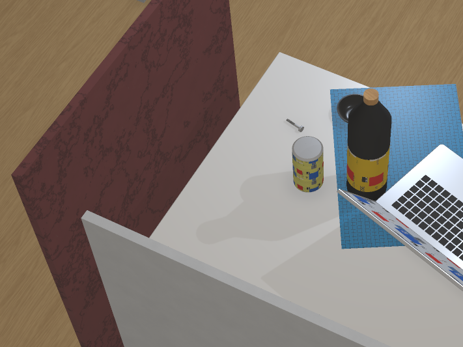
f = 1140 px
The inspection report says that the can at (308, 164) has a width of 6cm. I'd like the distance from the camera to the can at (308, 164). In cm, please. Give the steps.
True span = 6.0 cm, as given
Edge pixels: (292, 164), (323, 164)
Span in the image = 323 - 292 = 31 px
Depth = focal length * true span / span in the image = 1140 * 6.0 / 31 = 220.6 cm
